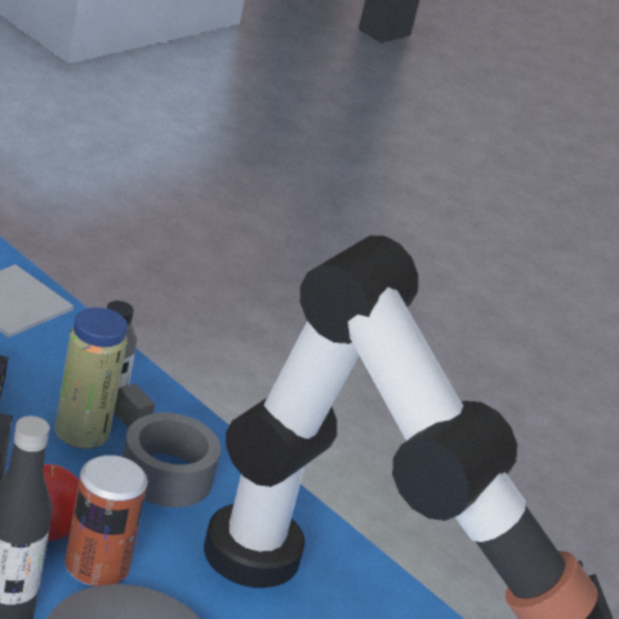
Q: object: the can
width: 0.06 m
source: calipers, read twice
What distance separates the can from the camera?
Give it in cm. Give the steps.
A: Physical span = 6.0 cm (given)
Edges: (73, 514), (136, 527)
Apparent span = √((136 − 73)² + (527 − 514)²) = 64 px
Focal length ≈ 1910 px
Distance from the camera = focal length × physical span ÷ apparent span = 1910 × 6.0 ÷ 64 = 179.1 cm
